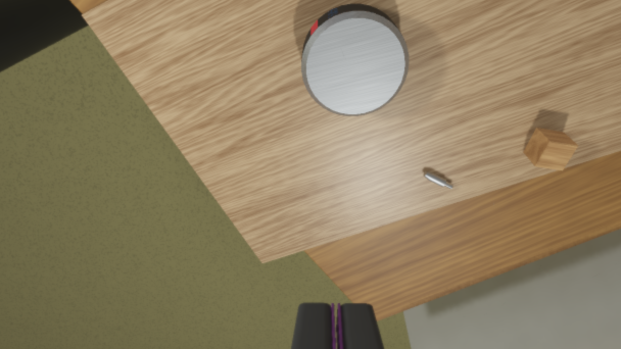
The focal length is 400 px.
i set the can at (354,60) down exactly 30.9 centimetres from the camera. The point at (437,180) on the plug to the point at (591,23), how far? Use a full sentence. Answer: A string stretched from the point at (437,180) on the plug to the point at (591,23) would measure 18.1 centimetres.
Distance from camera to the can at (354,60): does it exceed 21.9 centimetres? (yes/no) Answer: yes
